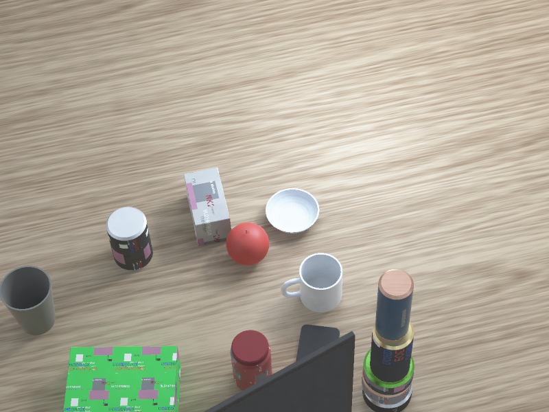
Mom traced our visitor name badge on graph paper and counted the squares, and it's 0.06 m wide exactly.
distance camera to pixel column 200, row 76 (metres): 2.51
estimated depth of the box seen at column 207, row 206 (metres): 2.23
